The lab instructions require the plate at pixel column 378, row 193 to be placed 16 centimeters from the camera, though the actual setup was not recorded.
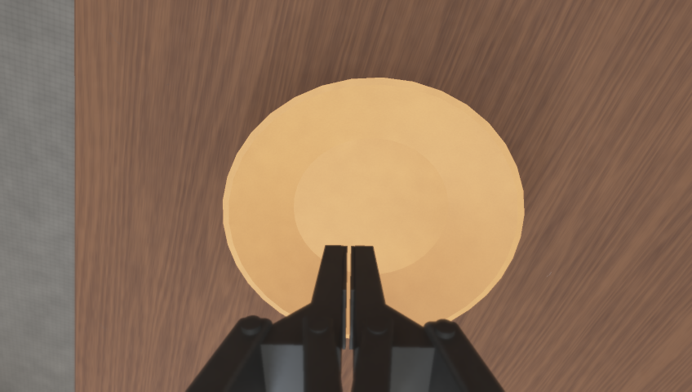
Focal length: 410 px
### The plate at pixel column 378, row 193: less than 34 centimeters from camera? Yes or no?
Yes.

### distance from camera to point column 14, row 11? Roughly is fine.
76 centimeters.

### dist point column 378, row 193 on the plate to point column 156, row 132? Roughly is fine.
12 centimeters.

